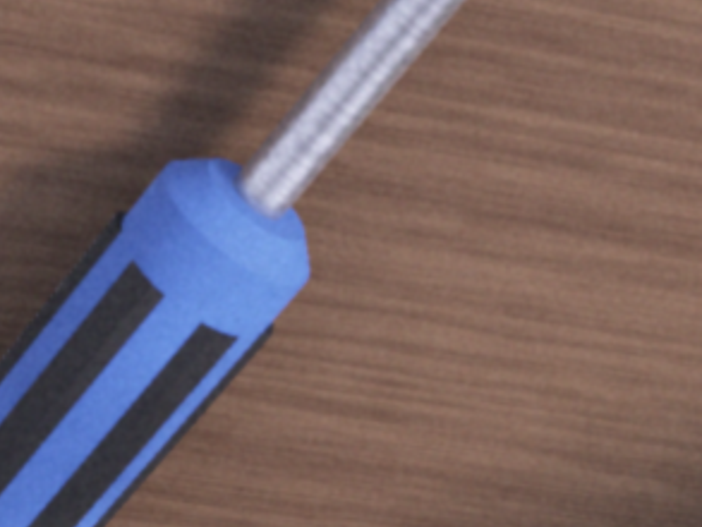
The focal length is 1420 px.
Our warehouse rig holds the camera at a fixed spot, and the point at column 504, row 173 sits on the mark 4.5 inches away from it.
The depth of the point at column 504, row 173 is 4.5 inches.
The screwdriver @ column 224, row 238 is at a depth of 4 inches.
